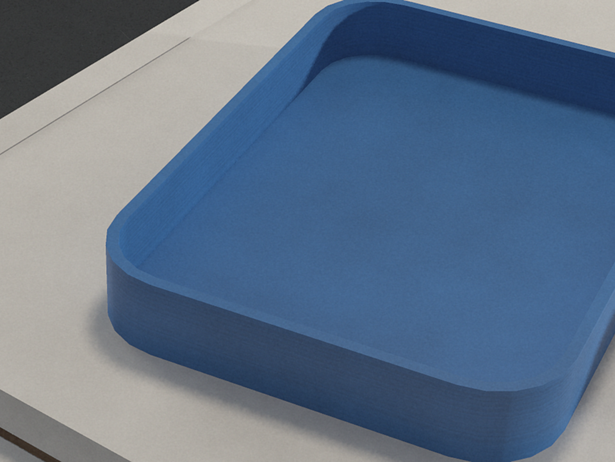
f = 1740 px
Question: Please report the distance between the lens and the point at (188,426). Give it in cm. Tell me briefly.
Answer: 39.9 cm, roughly.

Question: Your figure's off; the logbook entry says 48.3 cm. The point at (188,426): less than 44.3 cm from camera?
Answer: No.

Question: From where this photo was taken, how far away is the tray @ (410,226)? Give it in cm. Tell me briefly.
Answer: Depth: 55.9 cm.

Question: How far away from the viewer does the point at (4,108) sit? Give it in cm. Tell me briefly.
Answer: 327.7 cm from the camera.

